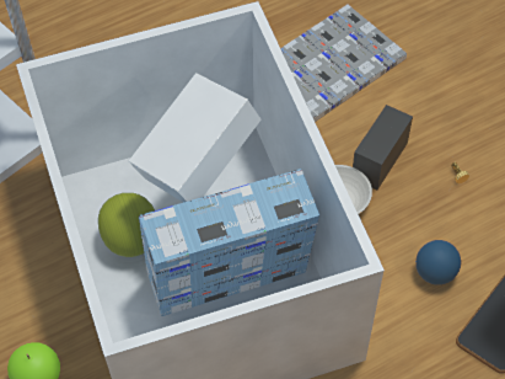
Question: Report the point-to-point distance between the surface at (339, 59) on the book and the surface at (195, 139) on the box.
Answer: about 405 mm

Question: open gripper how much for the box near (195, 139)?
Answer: about 94 mm

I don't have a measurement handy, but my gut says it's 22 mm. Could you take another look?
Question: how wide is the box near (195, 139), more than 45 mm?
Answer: yep

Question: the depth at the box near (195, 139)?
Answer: about 1157 mm

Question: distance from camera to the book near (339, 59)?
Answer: about 1477 mm

